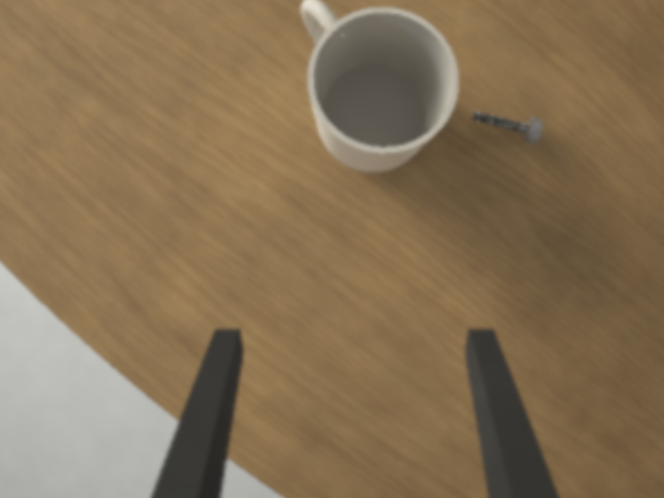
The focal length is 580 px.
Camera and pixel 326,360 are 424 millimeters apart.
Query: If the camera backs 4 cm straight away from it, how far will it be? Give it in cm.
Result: 46.4
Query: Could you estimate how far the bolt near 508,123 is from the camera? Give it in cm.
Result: 40.1
